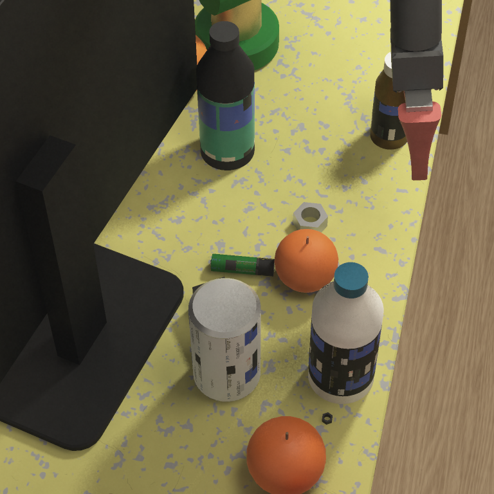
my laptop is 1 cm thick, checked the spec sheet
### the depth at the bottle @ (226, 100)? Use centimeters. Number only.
131.3

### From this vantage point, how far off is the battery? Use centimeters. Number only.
130.7

